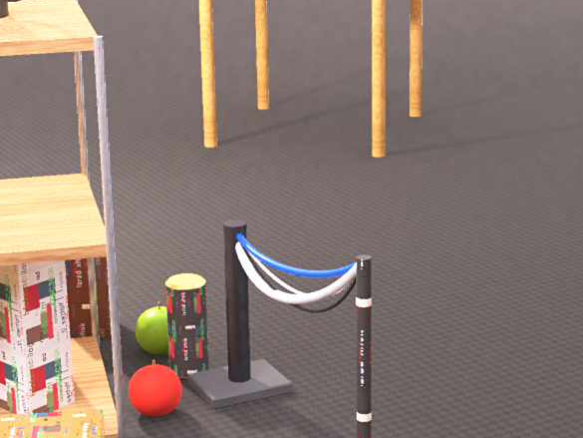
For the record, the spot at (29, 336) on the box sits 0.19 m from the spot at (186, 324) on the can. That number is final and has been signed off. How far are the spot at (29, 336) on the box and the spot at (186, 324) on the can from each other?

0.19 m

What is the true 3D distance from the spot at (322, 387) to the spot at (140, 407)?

0.2 m

